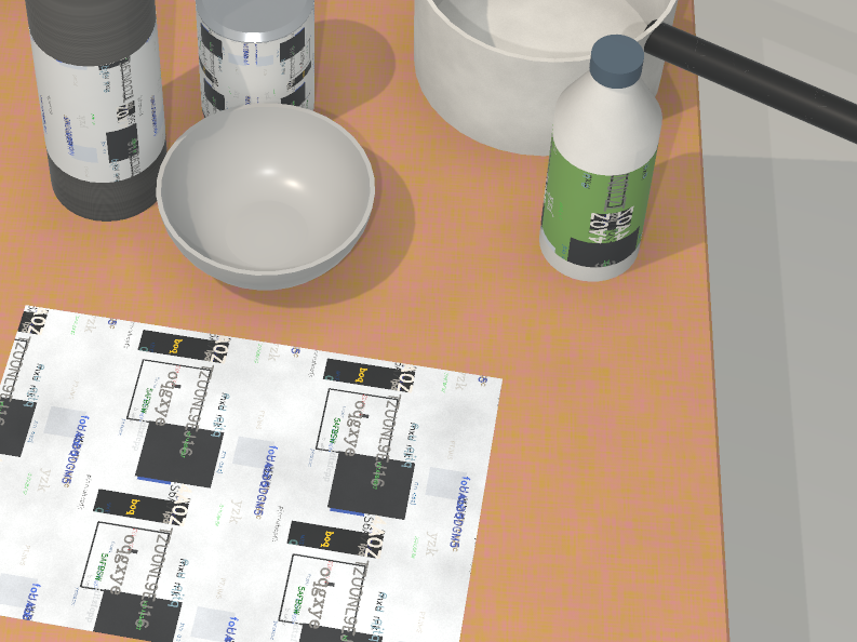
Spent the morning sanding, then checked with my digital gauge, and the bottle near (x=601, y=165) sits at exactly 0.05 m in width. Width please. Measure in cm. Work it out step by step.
True span: about 5.0 cm (your figure)
There's nothing to calculate: the width is 5.0 cm.
